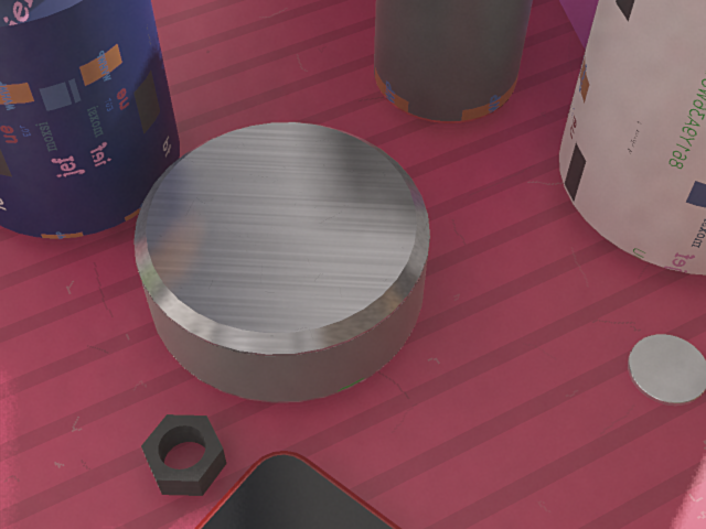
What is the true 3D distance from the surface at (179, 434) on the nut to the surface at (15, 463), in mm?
46mm
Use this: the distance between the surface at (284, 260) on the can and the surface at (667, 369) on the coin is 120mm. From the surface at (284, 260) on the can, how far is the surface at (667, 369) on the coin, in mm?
120mm
